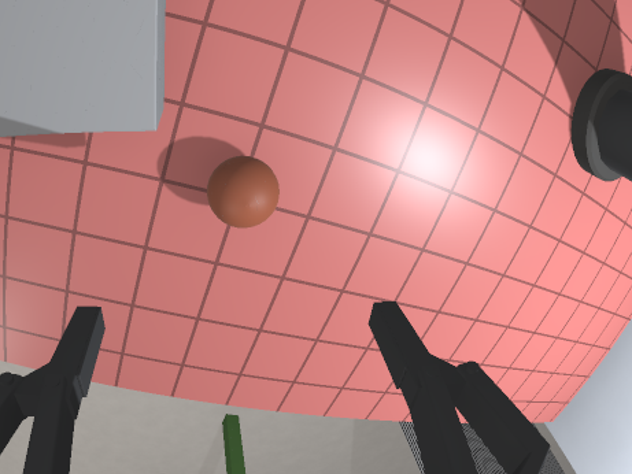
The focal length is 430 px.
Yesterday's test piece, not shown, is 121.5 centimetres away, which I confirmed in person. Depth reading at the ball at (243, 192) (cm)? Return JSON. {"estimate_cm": 21.3}
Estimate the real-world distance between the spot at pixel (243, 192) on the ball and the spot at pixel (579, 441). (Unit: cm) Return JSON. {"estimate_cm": 55.9}
